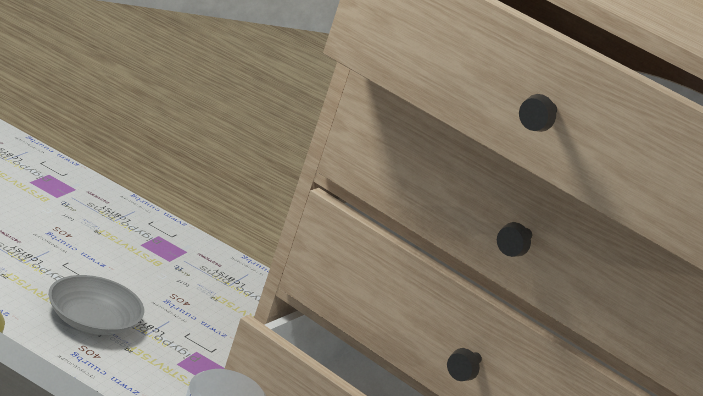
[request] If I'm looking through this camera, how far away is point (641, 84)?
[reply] Around 1054 mm.
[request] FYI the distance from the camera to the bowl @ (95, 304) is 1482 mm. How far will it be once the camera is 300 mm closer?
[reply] Going by the figure you gave, it's 1182 mm.
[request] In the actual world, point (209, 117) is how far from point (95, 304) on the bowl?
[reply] Straight line: 2157 mm.
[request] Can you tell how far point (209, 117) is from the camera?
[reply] 3616 mm from the camera.
